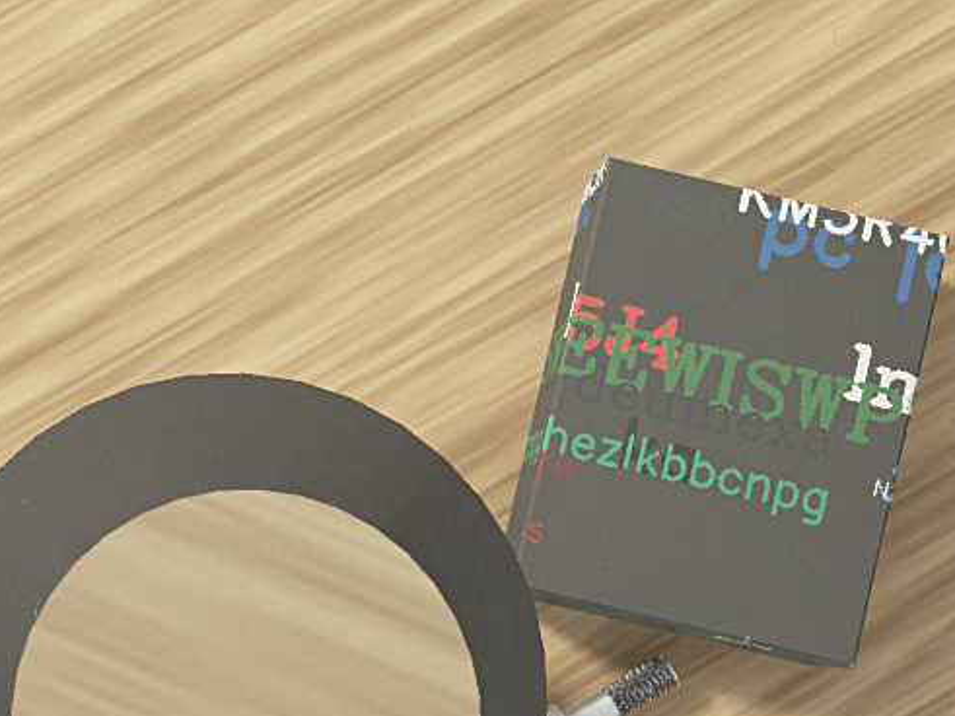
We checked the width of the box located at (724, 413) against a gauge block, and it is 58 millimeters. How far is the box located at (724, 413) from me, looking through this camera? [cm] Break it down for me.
Actual span = 5.8 cm (from the question)
Edge pixels: (542, 372), (899, 455)
Apparent span = √((899 − 542)² + (455 − 372)²) = 367 px
Focal length ≈ 2100 px
Depth = focal length × actual span / apparent span = 2100 × 5.8 / 367 = 33.2 cm
